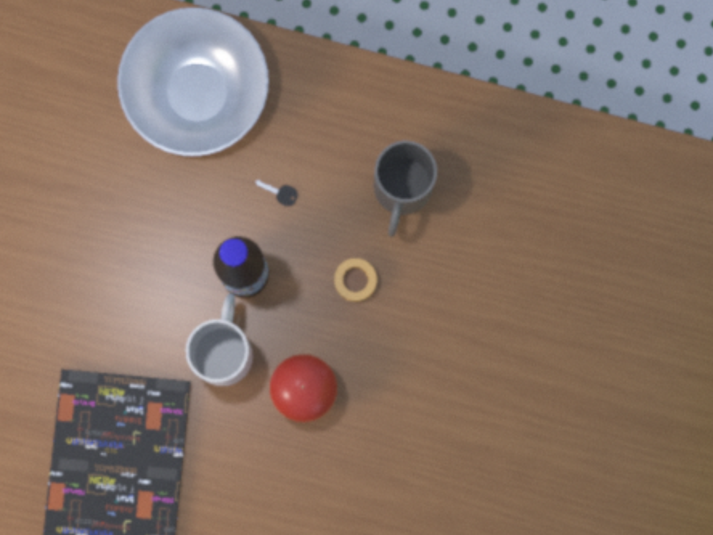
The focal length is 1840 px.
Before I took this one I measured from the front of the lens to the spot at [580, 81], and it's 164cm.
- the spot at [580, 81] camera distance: 164cm
